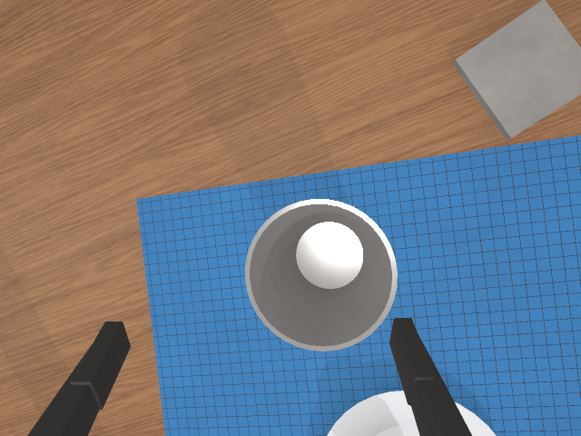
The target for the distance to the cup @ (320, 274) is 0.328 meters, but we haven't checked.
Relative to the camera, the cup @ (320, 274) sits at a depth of 0.319 meters.
